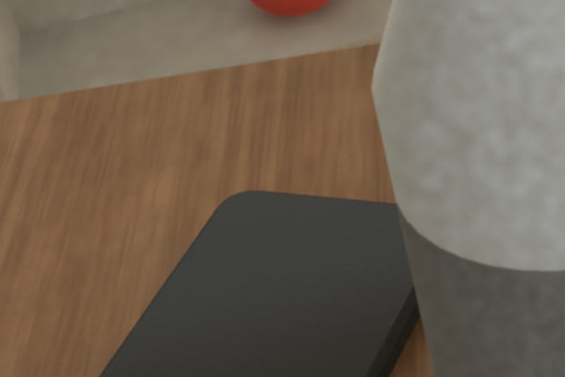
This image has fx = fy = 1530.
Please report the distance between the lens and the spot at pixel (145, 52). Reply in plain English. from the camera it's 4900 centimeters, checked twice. 4900 centimeters can't be right. It looks like about 148.9 centimeters.
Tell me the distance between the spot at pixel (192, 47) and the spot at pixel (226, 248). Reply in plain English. About 107.6 centimeters apart.
